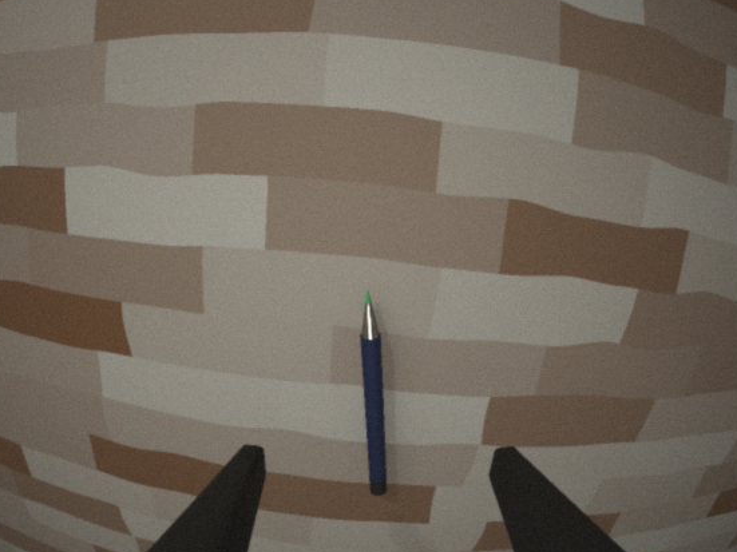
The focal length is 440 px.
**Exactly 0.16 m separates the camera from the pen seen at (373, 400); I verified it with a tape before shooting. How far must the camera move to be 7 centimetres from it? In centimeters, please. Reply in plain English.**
Going by the figure you gave, it's 9 centimetres.

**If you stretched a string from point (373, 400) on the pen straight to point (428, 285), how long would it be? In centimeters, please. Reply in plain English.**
It comes to 4.7 centimetres.

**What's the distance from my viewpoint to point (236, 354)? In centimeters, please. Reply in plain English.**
The depth is 16.3 centimetres.

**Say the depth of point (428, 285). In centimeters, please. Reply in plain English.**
The depth is 15.5 centimetres.

